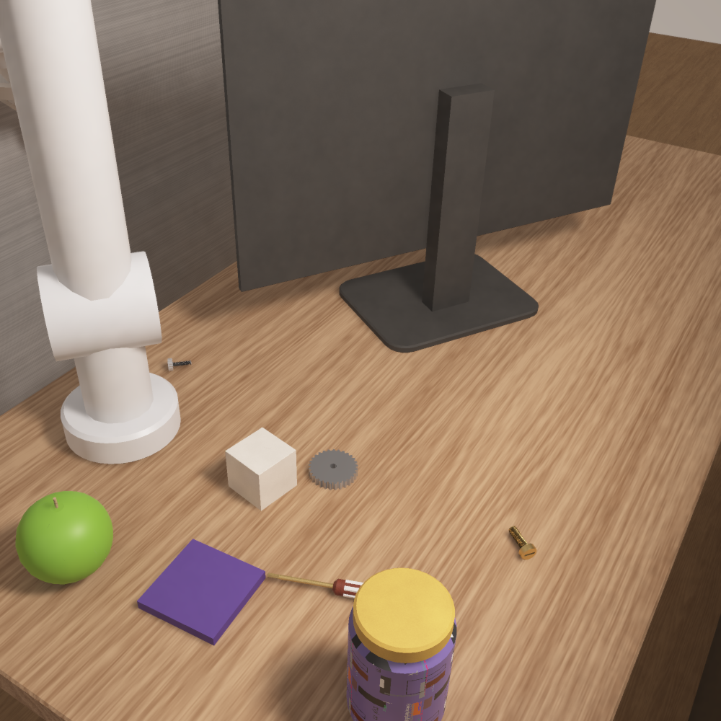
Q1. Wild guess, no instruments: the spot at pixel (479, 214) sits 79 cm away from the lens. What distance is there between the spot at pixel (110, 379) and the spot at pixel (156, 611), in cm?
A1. Just about 22.7 cm.

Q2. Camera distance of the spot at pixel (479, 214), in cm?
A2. It's about 101.1 cm away.

